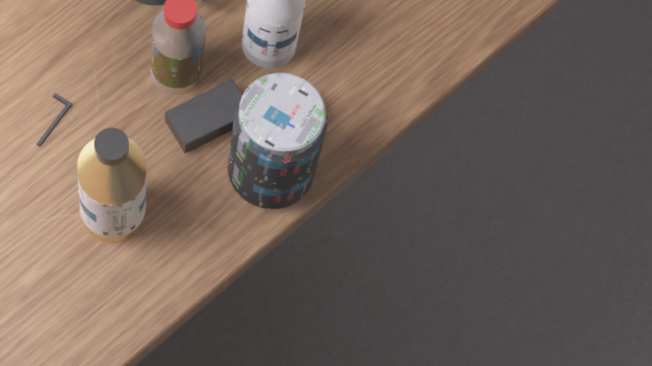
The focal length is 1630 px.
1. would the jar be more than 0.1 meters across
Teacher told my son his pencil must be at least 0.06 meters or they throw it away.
No.
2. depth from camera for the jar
About 1.41 meters from the camera.
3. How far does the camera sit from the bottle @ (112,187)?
Roughly 1.41 meters from the viewpoint.
